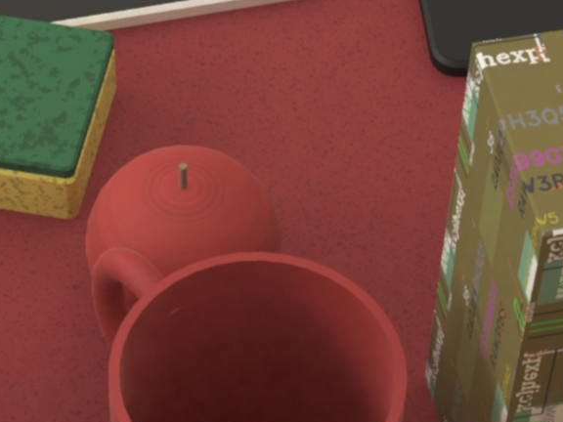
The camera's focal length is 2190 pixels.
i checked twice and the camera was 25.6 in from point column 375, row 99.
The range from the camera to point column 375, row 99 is 25.6 in.
